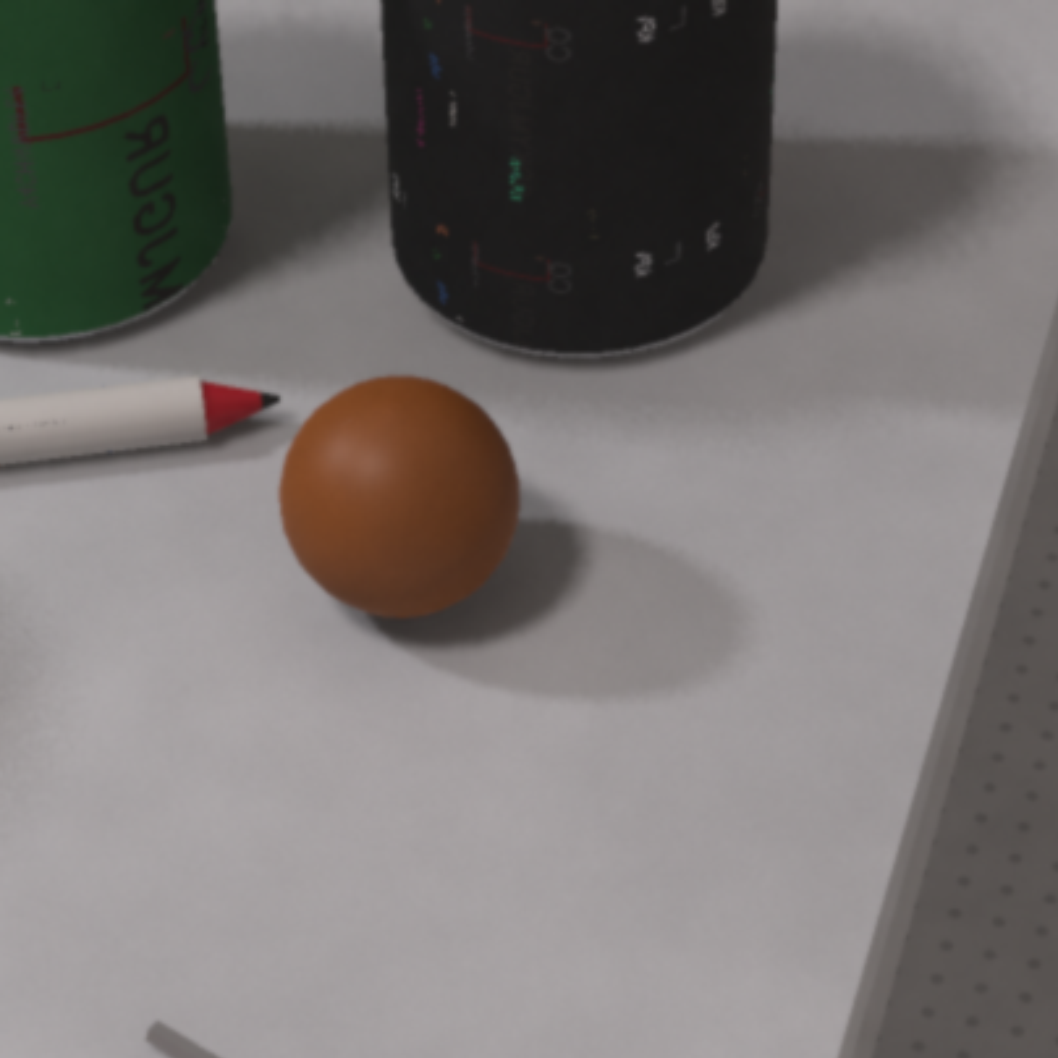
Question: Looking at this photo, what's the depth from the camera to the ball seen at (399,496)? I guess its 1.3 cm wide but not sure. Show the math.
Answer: Actual size ≈ 4.2 cm
Edge pixels: (292, 549), (508, 441)
Apparent size = √((508 - 292)² + (549 - 441)²) = 241 px
Focal length ≈ 3900 px
Depth = focal length × actual size / apparent size = 3900 × 4.2 / 241 = 68.0 cm
